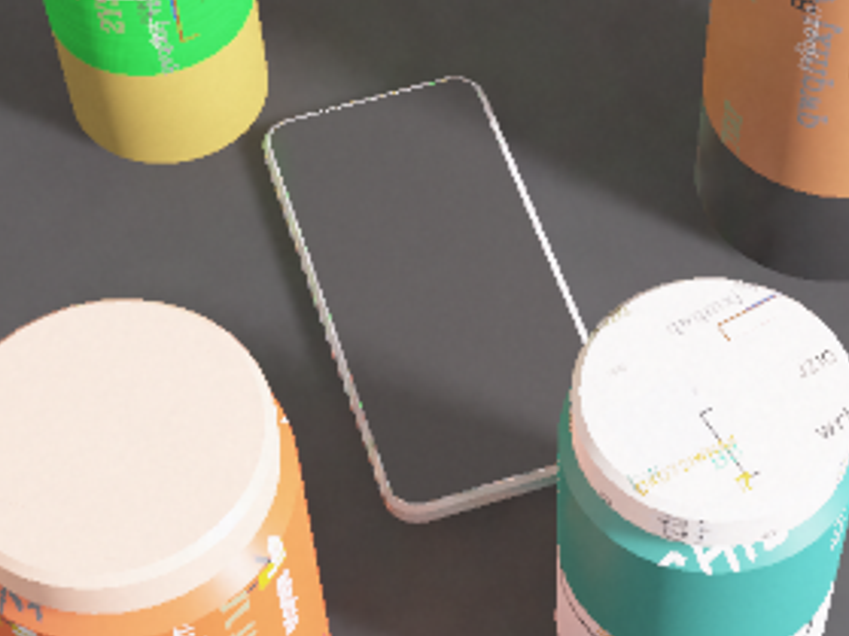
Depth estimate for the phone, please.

636 millimetres

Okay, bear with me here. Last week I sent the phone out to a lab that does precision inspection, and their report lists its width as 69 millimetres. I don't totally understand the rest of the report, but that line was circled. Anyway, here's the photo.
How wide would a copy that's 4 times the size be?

276 millimetres

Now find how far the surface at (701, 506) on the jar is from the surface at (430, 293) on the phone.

181 millimetres

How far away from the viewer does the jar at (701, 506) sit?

476 millimetres

